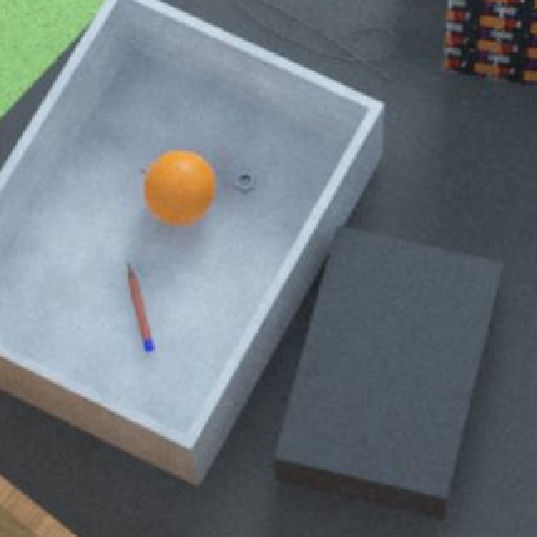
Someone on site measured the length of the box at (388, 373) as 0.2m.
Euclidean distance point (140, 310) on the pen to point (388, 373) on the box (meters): 0.21
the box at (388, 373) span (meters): 0.2
